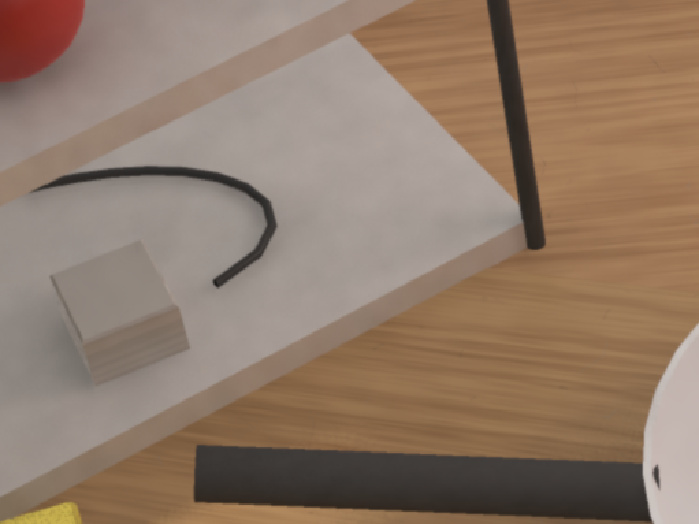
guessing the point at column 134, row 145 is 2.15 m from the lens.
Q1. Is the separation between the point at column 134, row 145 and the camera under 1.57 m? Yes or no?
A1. yes

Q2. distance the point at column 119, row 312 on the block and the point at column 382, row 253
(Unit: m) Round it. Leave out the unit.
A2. 0.12

